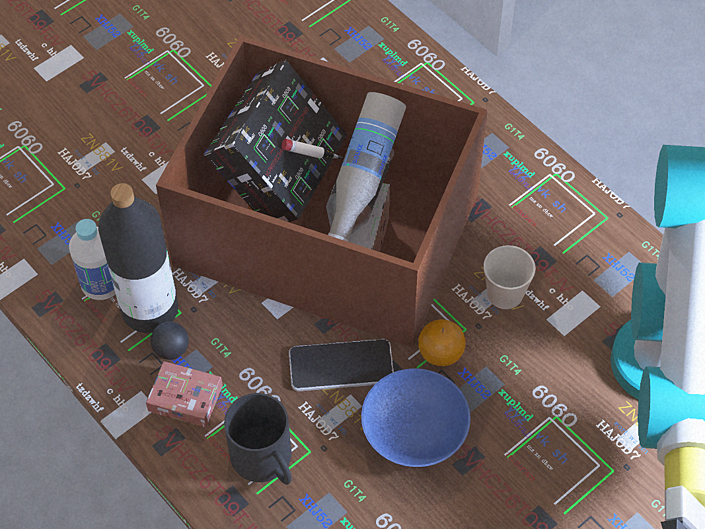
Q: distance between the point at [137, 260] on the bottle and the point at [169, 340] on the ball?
Around 0.16 m.
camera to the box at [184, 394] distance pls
Around 2.18 m.
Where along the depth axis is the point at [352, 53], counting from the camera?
Around 2.55 m.
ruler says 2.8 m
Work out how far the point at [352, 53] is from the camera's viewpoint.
2.8 m.
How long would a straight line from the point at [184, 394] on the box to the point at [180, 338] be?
Around 0.09 m.
